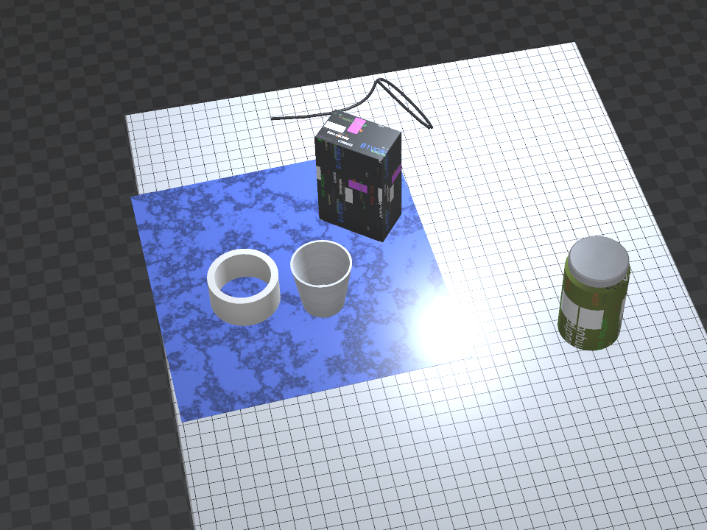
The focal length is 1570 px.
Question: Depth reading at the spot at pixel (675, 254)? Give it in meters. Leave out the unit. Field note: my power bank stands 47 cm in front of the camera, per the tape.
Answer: 3.37

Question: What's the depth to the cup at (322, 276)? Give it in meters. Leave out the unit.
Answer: 2.13

